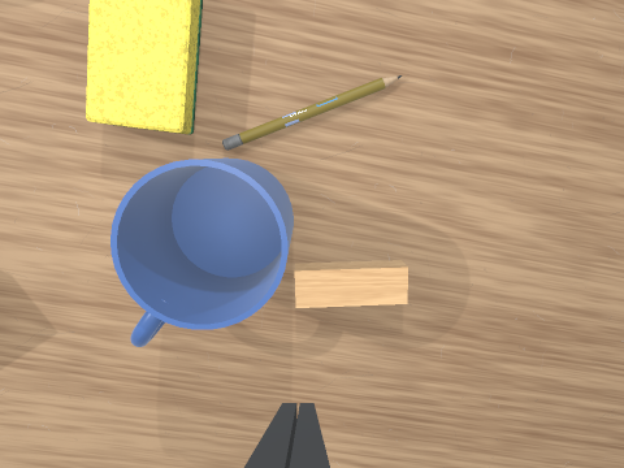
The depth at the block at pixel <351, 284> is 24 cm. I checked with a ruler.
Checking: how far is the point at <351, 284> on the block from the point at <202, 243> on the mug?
about 8.4 cm
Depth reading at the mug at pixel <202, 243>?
about 25 cm
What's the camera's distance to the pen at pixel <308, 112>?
about 23.5 cm
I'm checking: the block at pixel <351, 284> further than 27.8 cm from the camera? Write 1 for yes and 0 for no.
0
